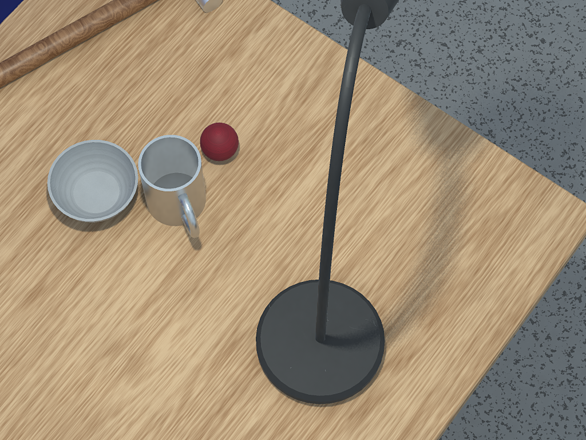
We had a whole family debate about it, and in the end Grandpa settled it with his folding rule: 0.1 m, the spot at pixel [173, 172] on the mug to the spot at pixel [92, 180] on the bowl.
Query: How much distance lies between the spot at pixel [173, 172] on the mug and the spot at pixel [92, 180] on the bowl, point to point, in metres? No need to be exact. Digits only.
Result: 0.1
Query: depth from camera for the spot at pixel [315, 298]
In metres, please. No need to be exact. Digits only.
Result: 1.6
